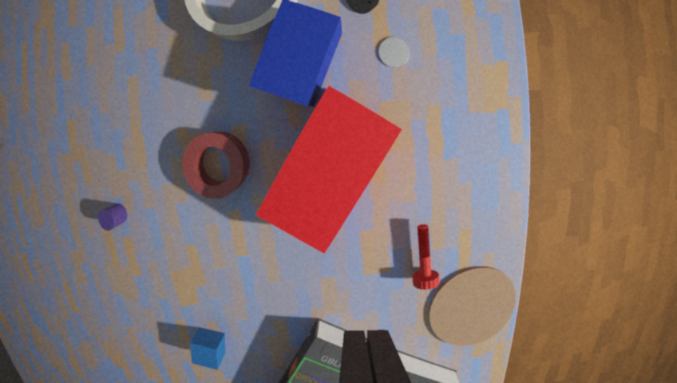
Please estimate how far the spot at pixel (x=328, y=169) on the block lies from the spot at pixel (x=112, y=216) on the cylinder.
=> Between the spot at pixel (x=328, y=169) on the block and the spot at pixel (x=112, y=216) on the cylinder, the distance is 210 millimeters.
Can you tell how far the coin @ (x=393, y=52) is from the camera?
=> The coin @ (x=393, y=52) has a depth from the camera of 261 millimeters.
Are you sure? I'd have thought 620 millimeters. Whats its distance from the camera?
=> In camera coordinates, the coin @ (x=393, y=52) has a depth of 261 millimeters.
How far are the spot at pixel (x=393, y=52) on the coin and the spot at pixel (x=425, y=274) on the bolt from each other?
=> Going straight from the spot at pixel (x=393, y=52) on the coin to the spot at pixel (x=425, y=274) on the bolt covers 185 millimeters.
